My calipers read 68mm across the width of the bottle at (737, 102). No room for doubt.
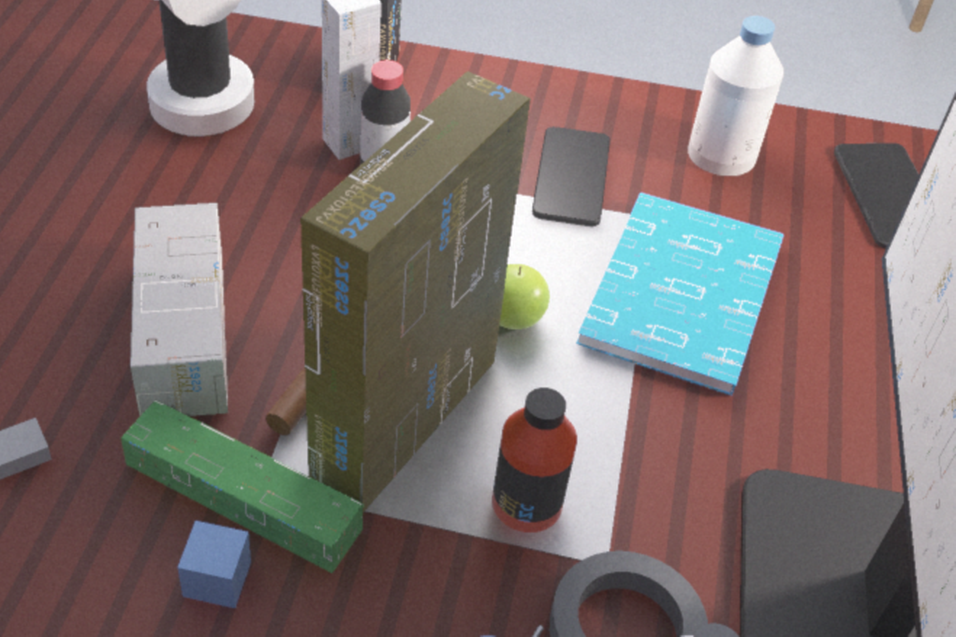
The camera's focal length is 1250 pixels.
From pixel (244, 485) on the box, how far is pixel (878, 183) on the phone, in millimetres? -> 733mm
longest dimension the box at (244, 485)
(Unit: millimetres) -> 204mm
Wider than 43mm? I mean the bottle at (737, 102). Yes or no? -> yes
